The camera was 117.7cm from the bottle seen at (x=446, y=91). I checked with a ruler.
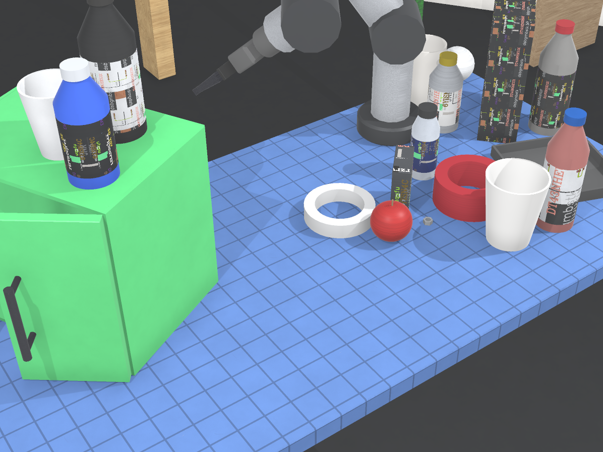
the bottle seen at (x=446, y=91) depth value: 117.7cm
